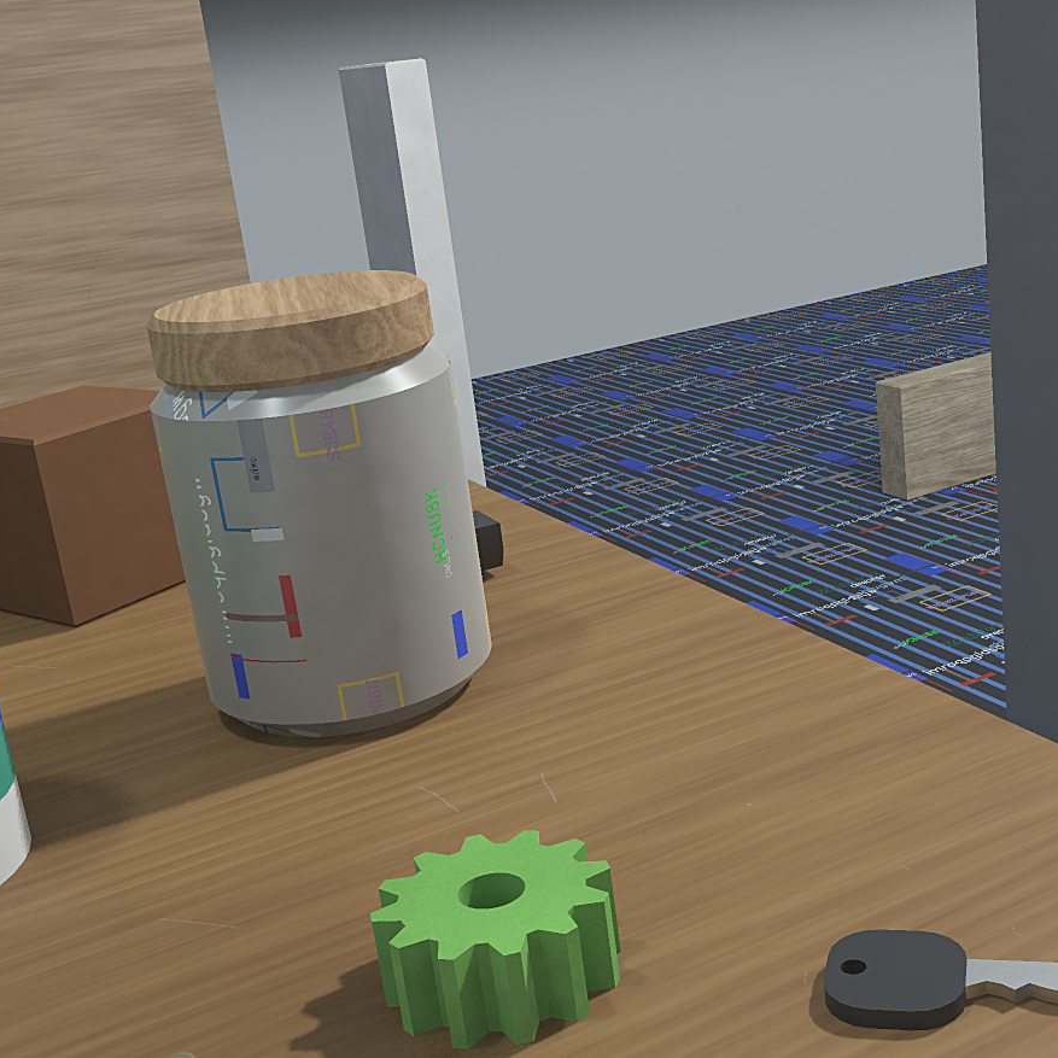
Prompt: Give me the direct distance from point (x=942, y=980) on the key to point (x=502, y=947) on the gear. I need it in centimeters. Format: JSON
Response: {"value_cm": 6.6}

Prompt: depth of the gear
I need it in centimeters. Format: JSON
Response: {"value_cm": 23.7}

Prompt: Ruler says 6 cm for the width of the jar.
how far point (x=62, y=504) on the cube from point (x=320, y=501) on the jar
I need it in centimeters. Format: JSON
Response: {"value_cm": 12.9}

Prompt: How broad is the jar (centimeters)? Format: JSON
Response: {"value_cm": 6}

